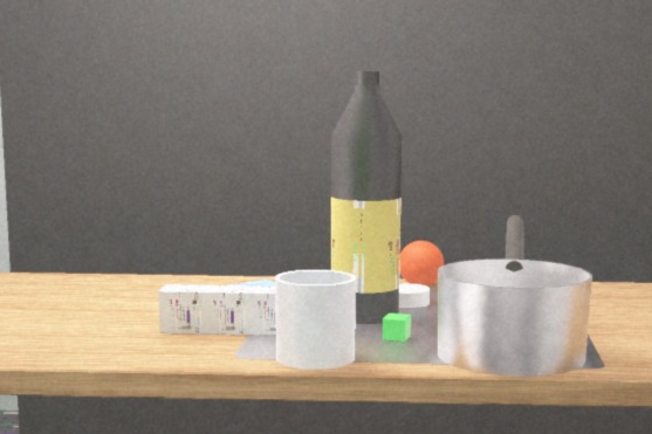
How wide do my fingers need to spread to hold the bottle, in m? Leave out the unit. 0.084
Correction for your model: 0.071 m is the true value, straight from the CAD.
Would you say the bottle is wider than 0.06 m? yes
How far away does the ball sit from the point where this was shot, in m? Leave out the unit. 1.295
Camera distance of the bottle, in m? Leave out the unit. 1.104
